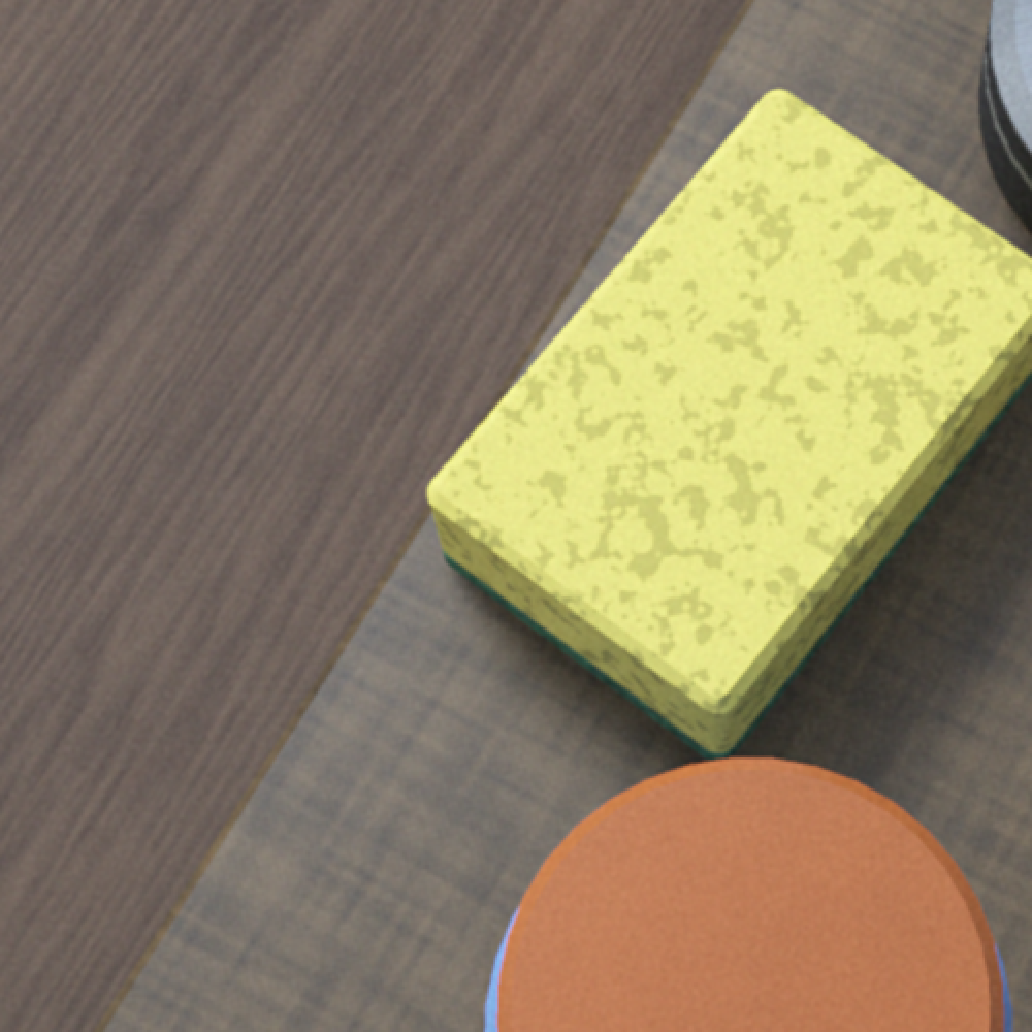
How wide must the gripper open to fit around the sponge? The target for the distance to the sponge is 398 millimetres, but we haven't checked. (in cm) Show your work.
Depth: about 50.8 cm
Endpoints: (595, 296), (902, 540)
Size in the image = sqrt((902 - 595)^2 + (540 - 296)^2) = 392 px
Focal length: about 2940 px
Physical size = depth * size in the image / focal length = 50.8 * 392 / 2940 = 6.8 cm
